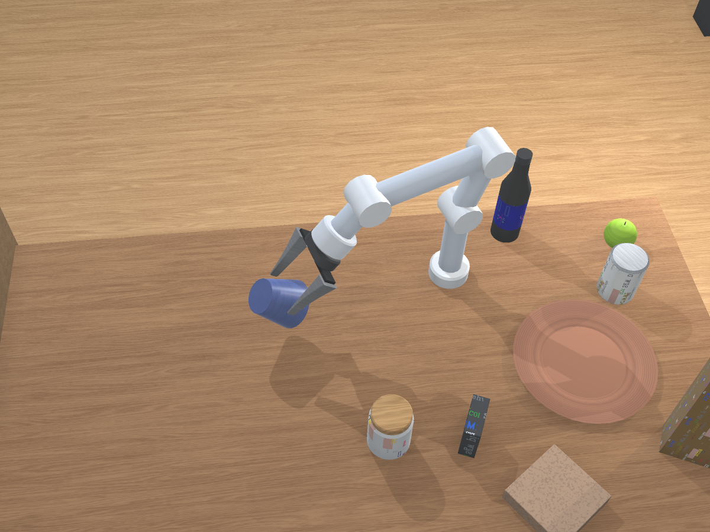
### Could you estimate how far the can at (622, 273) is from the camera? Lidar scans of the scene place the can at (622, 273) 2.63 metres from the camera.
2.63 metres

